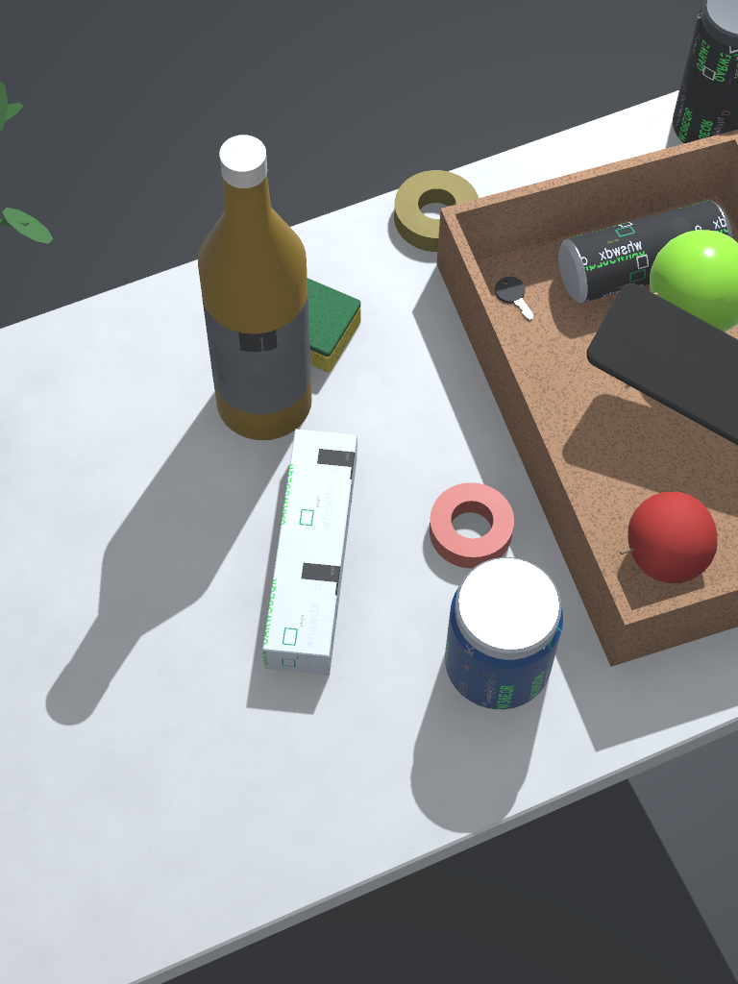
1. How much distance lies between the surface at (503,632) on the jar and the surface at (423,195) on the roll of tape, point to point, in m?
They're about 0.449m apart.
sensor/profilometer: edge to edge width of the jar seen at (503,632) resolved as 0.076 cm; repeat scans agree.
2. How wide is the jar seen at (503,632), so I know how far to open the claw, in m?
0.076 cm can't be right. It looks like about 0.076m.
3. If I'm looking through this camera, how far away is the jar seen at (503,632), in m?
Estimated at 1.161m.
